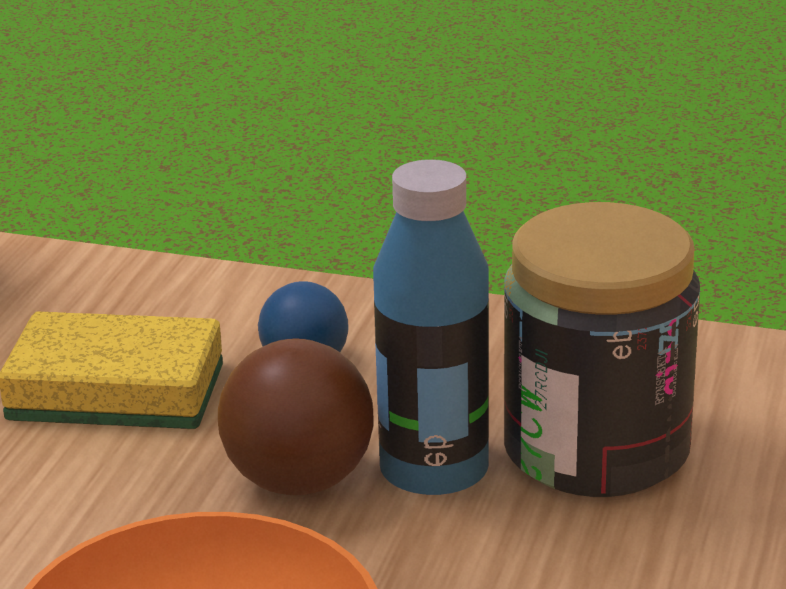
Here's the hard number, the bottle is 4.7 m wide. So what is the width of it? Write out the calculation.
4.7 m can't be right, so I'll go by the picture.
Depth ≈ 82.0 cm
Opposite edges: (374, 327), (488, 327)
Span in the image = 488 - 374 = 114 px
Focal length ≈ 1970 px
Real span = depth × span in the image / focal length = 82.0 × 114 / 1970 = 4.7 cm
